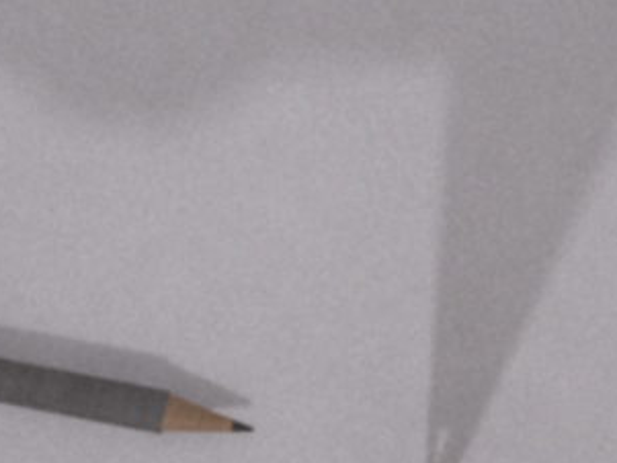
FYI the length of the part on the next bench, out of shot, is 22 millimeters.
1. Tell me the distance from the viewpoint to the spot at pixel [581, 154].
144 millimeters
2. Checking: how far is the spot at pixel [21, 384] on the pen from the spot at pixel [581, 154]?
137 millimeters
